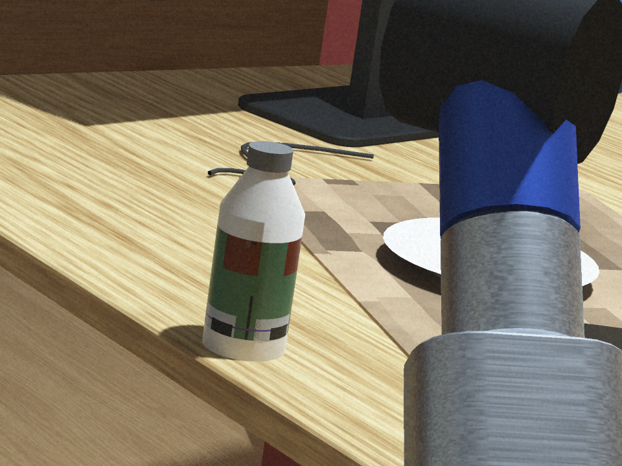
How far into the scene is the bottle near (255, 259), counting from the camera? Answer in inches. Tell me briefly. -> The depth of the bottle near (255, 259) is 49.7 inches.
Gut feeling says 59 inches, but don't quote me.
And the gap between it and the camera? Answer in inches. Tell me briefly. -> The distance between the lens and the bottle near (255, 259) is 49.7 inches.
